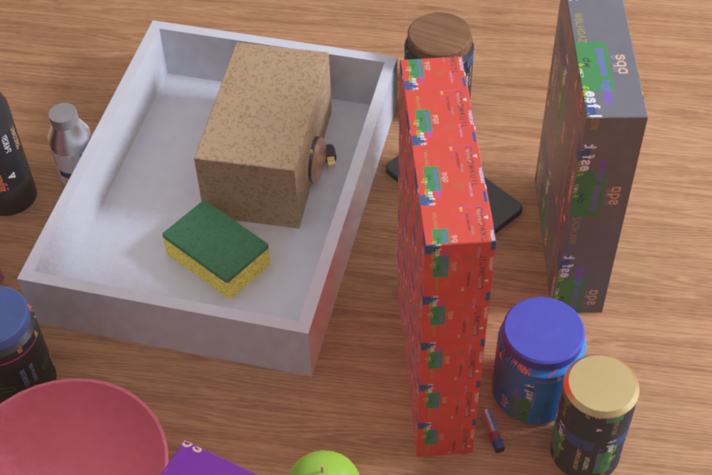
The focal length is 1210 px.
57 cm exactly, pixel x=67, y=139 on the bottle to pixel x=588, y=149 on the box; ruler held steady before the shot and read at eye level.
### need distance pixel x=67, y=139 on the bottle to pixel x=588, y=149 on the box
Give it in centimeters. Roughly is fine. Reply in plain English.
Measured in 3D, the distance from pixel x=67, y=139 on the bottle to pixel x=588, y=149 on the box is 57 cm.

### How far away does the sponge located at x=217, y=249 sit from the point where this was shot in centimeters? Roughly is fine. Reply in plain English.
The range from the camera to the sponge located at x=217, y=249 is 126 cm.

